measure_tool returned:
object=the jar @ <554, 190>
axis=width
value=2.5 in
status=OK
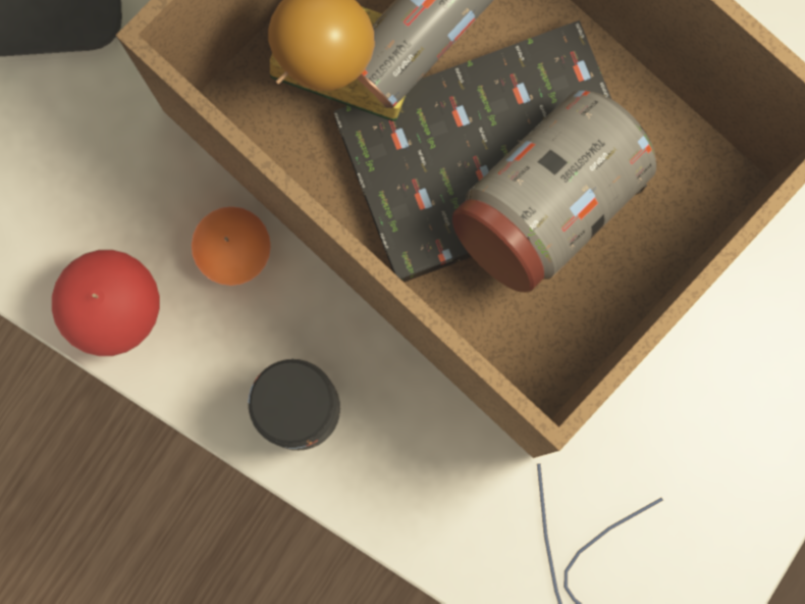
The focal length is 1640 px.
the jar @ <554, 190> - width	2.5 in
